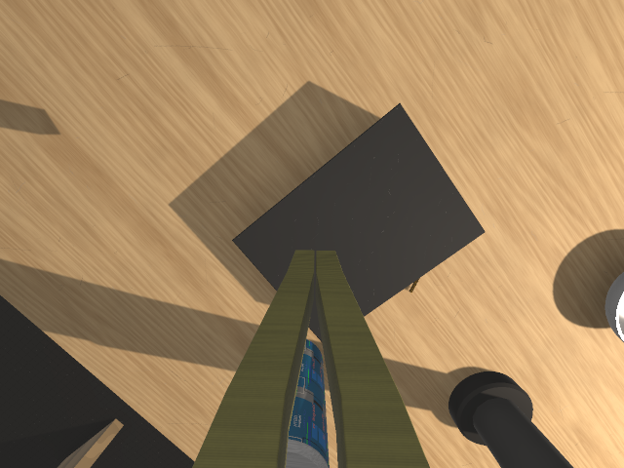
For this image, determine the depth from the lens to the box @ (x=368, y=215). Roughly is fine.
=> about 0.2 metres
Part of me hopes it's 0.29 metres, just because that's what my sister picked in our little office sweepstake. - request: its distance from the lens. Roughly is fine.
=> about 0.2 metres
